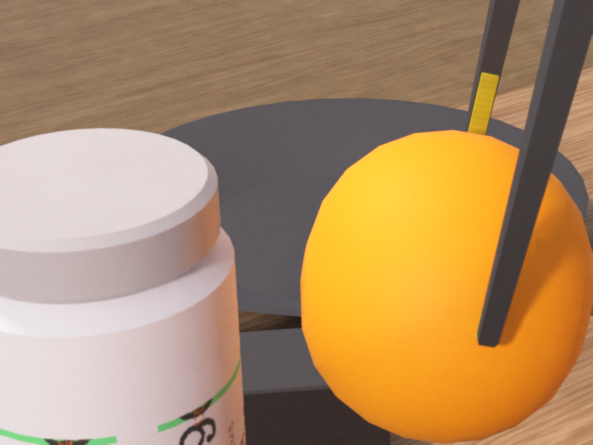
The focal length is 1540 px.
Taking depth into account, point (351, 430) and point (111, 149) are 6.1 inches apart.
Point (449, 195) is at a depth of 13.5 inches.
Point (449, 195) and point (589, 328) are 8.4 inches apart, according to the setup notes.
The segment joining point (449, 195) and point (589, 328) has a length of 8.4 inches.
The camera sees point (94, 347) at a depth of 12.3 inches.
